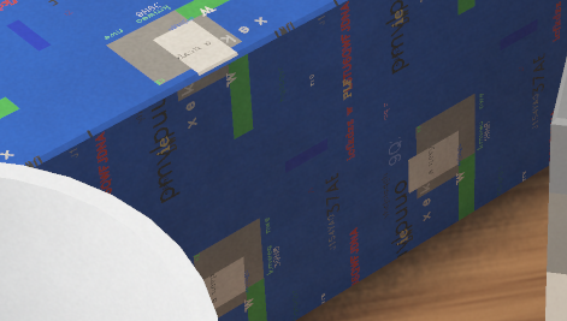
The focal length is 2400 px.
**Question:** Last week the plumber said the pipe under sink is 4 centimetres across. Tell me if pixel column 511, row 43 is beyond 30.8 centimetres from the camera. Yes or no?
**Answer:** Yes

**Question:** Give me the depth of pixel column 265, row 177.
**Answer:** 43.6 centimetres

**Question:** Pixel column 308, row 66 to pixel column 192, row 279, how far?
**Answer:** 12.8 centimetres

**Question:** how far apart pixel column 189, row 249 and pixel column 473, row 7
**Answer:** 7.2 centimetres

